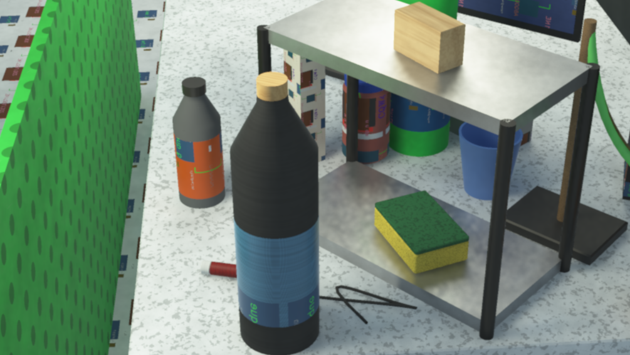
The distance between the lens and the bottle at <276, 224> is 41.5 in.
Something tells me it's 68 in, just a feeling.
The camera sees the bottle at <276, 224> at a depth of 41.5 in.
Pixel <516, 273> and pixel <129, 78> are 63 in apart.
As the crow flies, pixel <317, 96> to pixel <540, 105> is 16.4 in.
